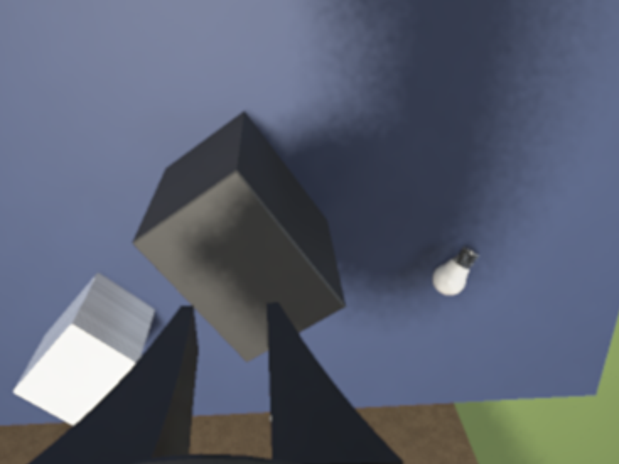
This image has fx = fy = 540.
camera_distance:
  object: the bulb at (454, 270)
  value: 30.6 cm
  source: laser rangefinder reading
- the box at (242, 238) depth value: 21 cm
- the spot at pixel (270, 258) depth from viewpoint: 21.5 cm
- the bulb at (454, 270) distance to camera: 30.6 cm
